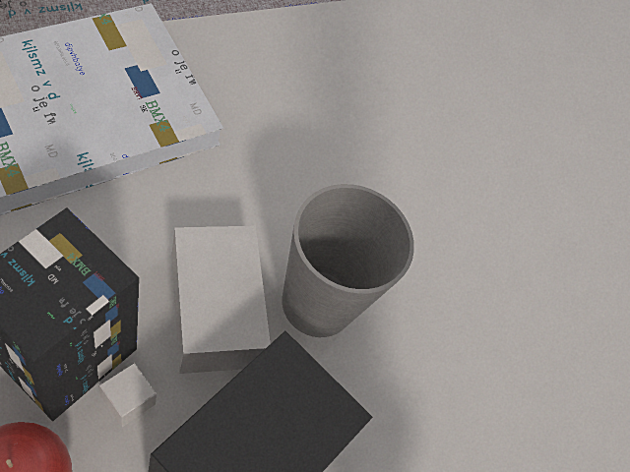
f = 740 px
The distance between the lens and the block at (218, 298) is 53.4 cm.
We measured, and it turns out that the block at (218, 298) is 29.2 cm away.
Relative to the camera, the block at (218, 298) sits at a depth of 29.2 cm.
